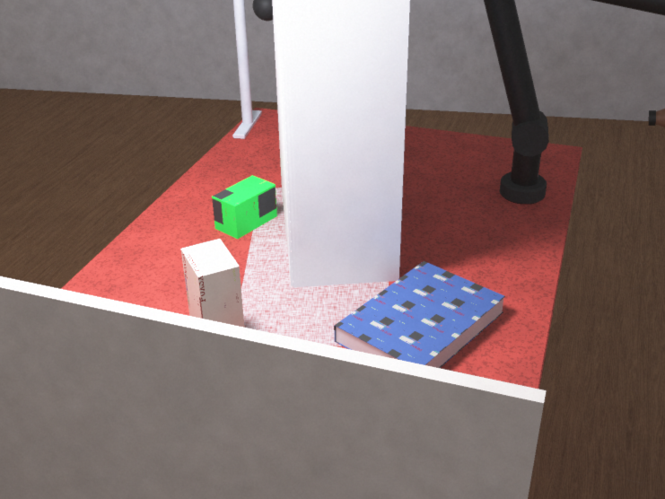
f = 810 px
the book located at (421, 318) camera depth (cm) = 133.4
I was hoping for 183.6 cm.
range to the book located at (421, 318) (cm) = 133.4
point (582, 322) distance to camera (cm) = 272.9
